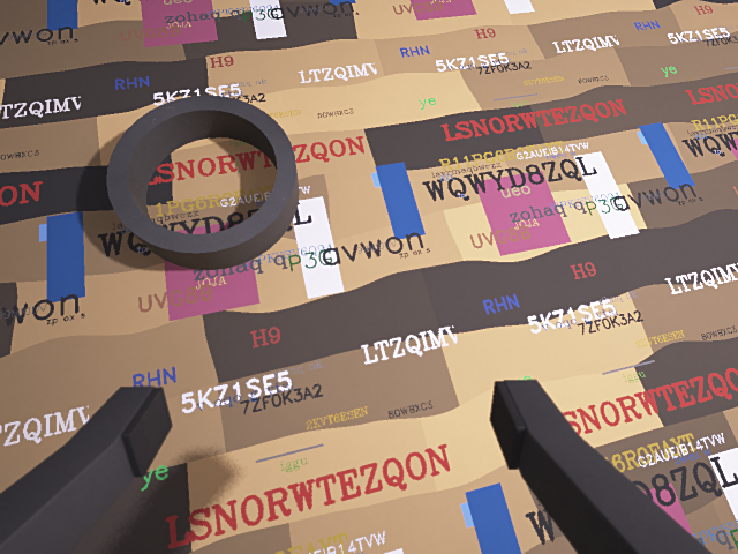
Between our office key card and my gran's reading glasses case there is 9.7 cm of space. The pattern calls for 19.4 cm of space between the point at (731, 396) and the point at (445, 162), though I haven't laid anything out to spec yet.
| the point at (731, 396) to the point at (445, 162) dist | 20.7 cm |
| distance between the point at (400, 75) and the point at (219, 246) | 17.2 cm |
